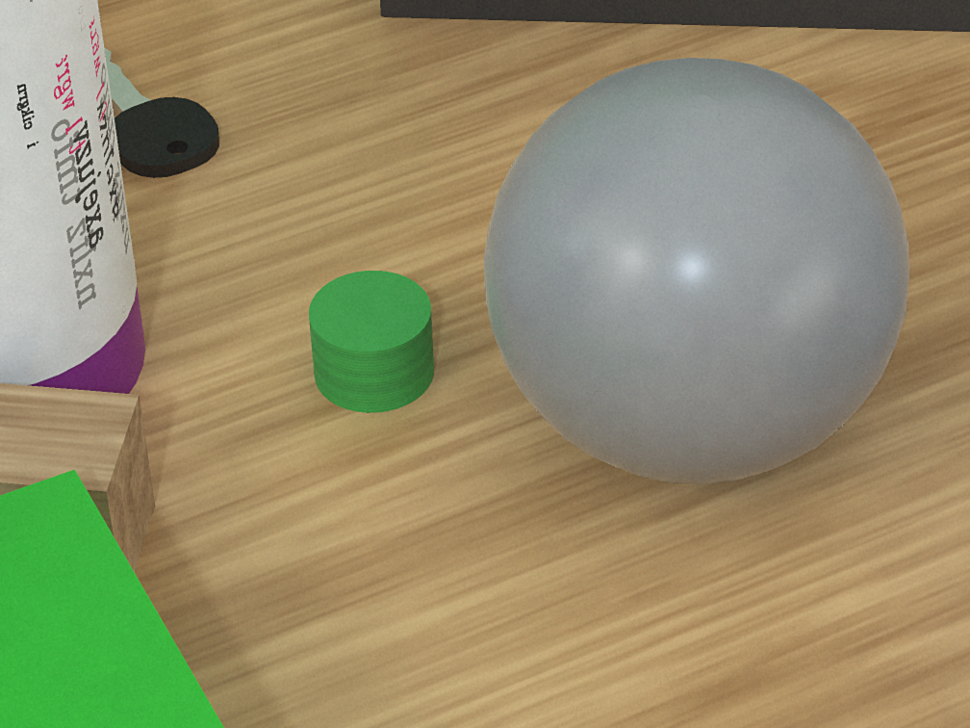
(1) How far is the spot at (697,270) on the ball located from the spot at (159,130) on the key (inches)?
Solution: 5.9 inches
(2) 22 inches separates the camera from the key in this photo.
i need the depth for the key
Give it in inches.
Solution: 22 inches
